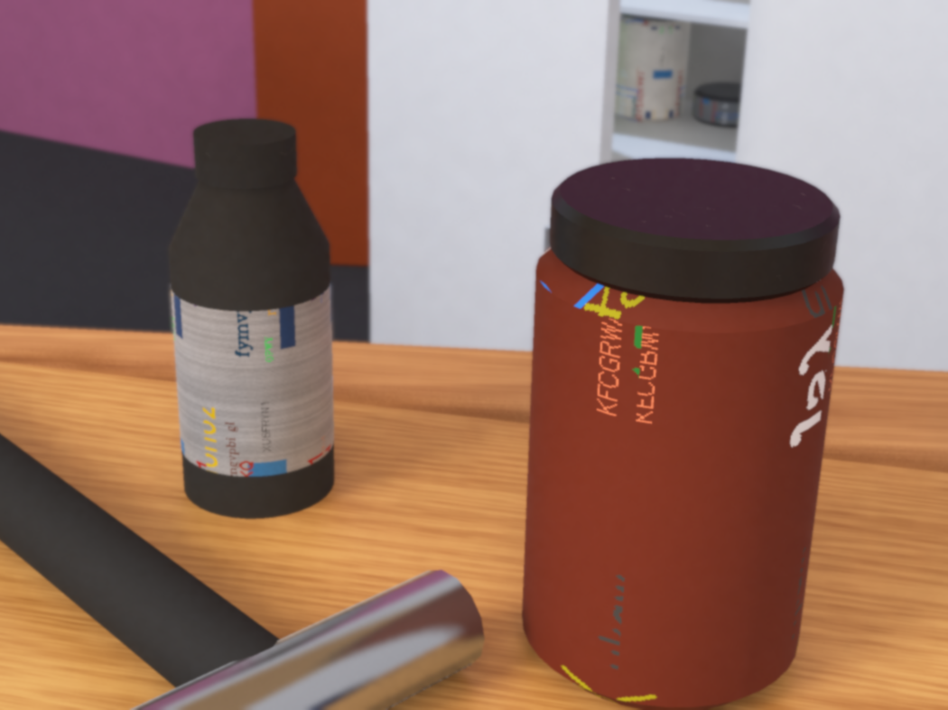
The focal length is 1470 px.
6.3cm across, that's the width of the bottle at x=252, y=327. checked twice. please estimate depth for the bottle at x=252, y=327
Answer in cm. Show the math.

True size = 6.3 cm (given)
Edges: (172, 320), (330, 316)
Apparent size = √((330 - 172)² + (320 - 316)²) = 158 px
Depth = focal length × true size / apparent size = 1470 × 6.3 / 158 = 58.6 cm
